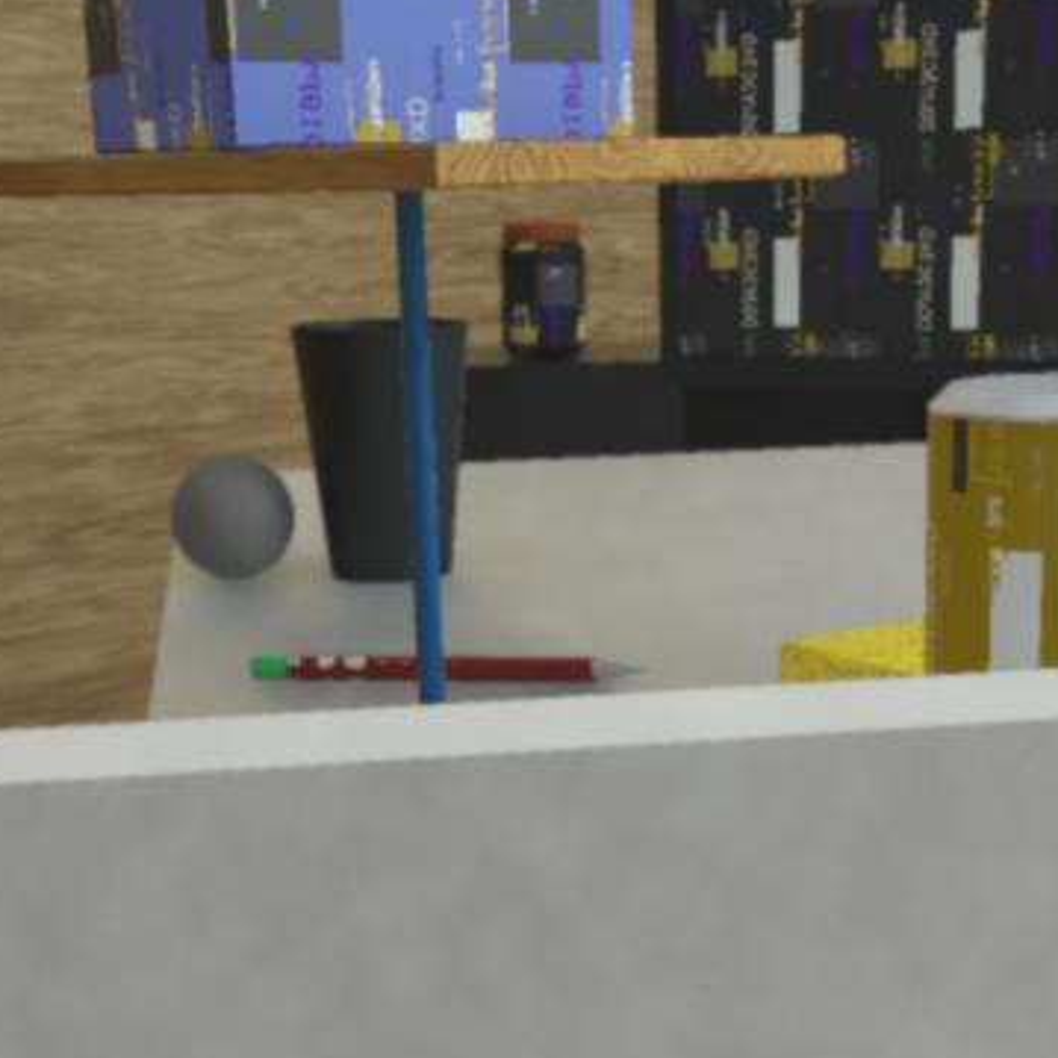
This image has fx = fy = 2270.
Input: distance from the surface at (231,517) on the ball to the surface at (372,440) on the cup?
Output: The distance is about 2.9 in.
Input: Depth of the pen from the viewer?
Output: I'd say 32.4 in.
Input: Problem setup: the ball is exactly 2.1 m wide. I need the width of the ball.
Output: That 2.1 m doesn't fit this picture. I'd estimate 2.1 in.
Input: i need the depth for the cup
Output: It's 39.4 in away.
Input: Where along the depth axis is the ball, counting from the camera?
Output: 39.9 in or so.
